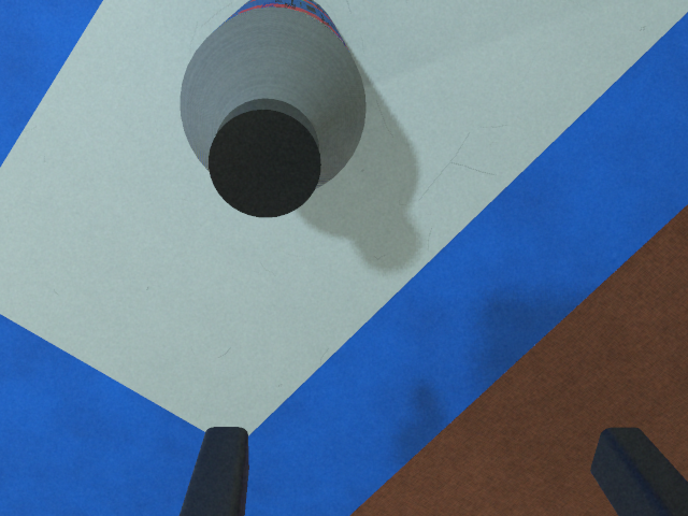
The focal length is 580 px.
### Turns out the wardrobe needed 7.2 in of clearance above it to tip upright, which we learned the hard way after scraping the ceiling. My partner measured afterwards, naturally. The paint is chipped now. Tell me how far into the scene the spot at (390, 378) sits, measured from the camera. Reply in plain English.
17.6 in.

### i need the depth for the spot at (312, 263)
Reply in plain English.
Close to 15.6 in.

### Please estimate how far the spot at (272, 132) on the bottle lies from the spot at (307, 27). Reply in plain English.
It comes to 2.4 in.

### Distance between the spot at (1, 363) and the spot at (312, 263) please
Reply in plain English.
About 9.6 in.

